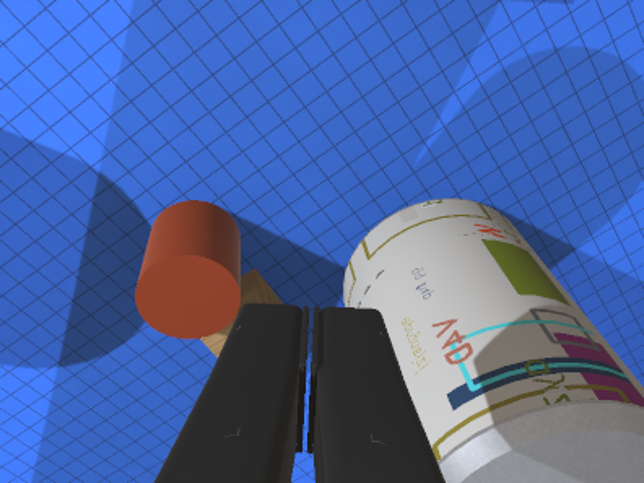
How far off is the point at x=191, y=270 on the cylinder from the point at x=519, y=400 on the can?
It comes to 0.101 meters.

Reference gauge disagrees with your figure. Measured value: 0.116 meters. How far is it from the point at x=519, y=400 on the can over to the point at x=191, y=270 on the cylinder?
You said it's 0.116 meters.

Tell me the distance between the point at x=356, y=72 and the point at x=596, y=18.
It comes to 0.093 meters.

